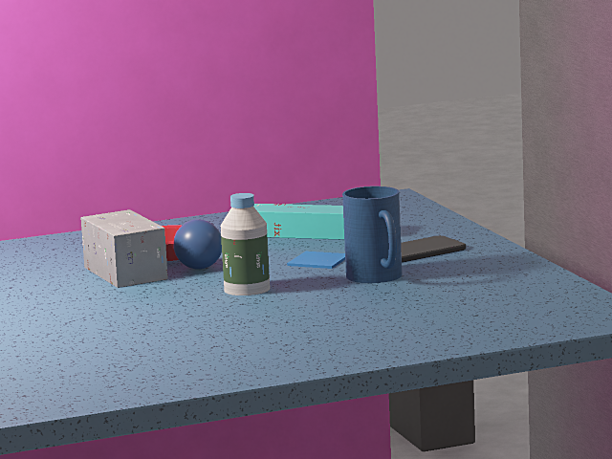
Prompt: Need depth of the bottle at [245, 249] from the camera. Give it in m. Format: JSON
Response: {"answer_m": 2.91}

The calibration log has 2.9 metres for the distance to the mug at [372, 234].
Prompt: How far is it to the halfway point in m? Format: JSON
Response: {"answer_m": 1.45}

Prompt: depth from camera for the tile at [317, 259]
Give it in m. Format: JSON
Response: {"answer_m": 3.03}

